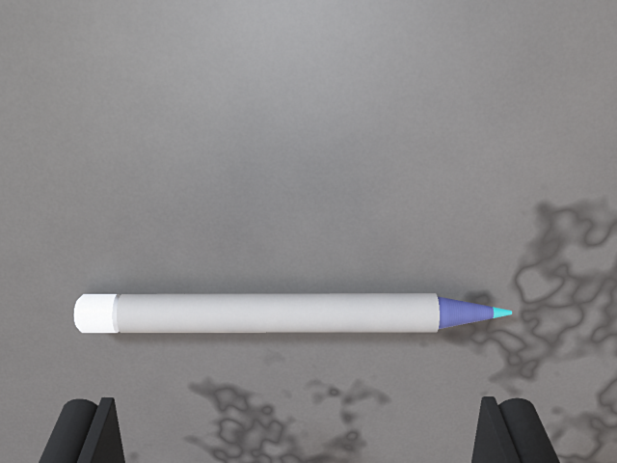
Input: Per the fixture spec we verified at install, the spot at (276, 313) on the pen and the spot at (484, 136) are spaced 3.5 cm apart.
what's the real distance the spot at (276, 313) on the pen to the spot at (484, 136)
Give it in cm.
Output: 3.5 cm
